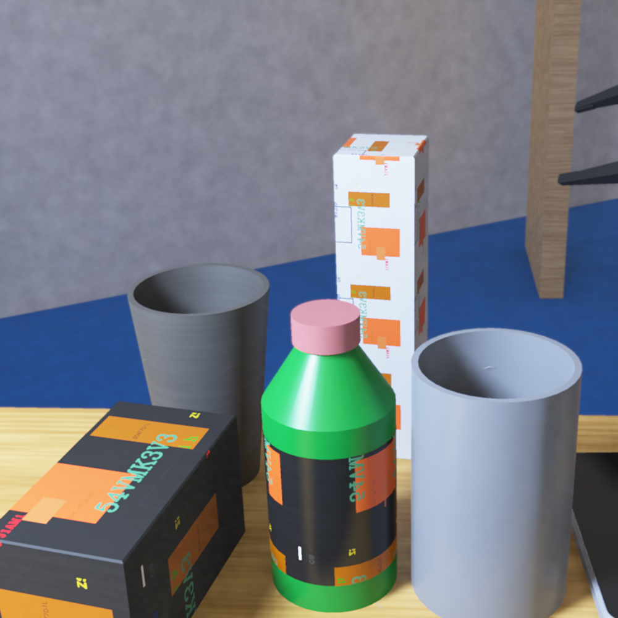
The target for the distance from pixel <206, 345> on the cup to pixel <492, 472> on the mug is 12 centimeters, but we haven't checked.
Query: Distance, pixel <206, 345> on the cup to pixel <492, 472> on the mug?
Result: 16.6 centimeters
